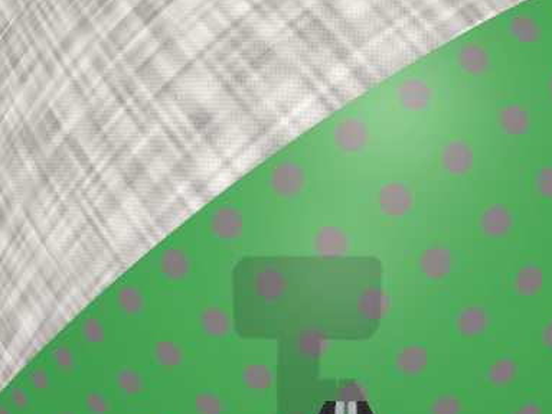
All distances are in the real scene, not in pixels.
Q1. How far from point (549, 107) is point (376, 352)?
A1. Around 109 mm.

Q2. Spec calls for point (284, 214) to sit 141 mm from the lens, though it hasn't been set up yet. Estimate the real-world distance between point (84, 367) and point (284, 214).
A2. Around 113 mm.

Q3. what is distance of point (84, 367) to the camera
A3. Around 155 mm.

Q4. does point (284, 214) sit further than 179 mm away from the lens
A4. No.

